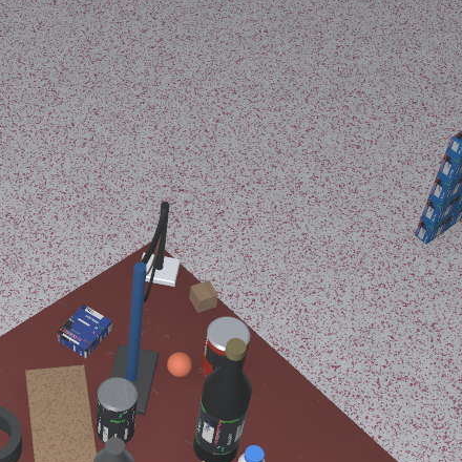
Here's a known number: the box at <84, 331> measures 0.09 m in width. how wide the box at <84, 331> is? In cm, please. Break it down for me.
Real size = 9.0 cm (given)
Answer: 9.0 cm
